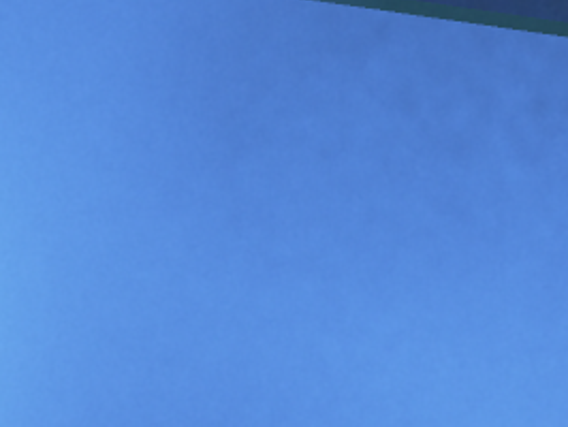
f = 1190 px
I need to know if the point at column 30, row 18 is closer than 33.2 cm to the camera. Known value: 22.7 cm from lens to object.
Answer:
Yes
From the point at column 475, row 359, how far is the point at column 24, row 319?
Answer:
9.3 cm
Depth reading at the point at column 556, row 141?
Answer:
22.6 cm
